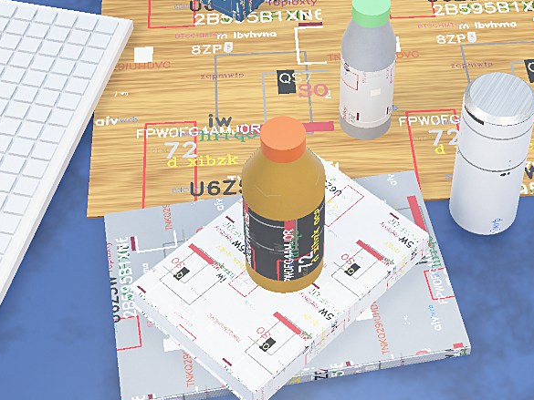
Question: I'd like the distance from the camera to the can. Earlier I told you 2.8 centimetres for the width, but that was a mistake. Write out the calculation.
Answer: Real span ~ 5.1 cm
Edge pixels: (457, 147), (526, 160)
Apparent span = sqrt((526 - 457)**2 + (160 - 147)**2) = 70 px
Focal length ~ 1270 px
Depth = focal length * real span / apparent span = 1270 * 5.1 / 70 = 92.5 cm
